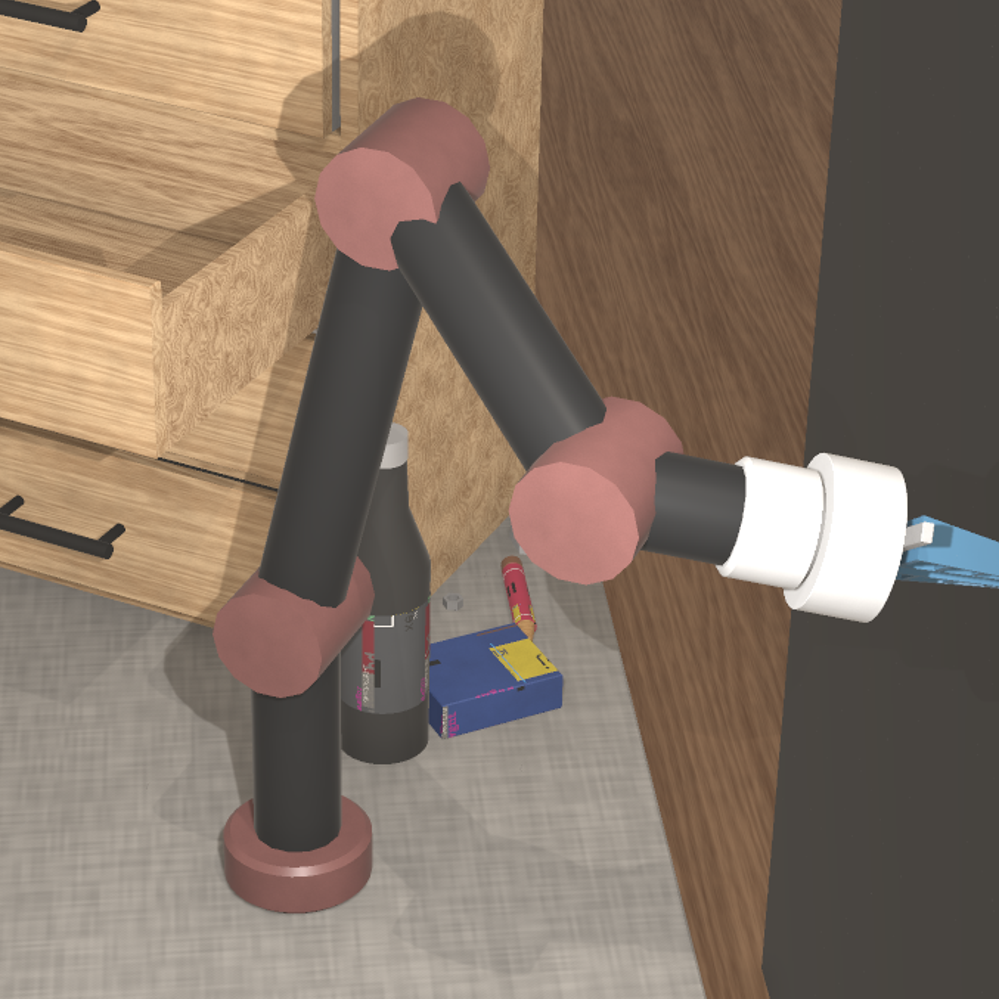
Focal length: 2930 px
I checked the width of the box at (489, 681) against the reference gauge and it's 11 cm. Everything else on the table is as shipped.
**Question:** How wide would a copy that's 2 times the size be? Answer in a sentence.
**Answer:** That comes to 22 cm.

